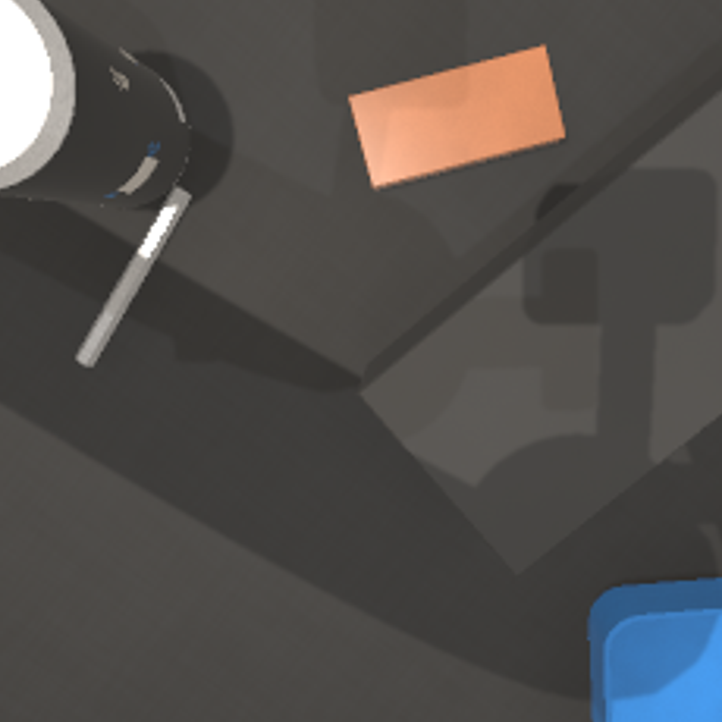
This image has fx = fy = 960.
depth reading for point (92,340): 0.384 m
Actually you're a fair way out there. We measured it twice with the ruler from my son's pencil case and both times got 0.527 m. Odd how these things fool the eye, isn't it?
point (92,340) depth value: 0.527 m
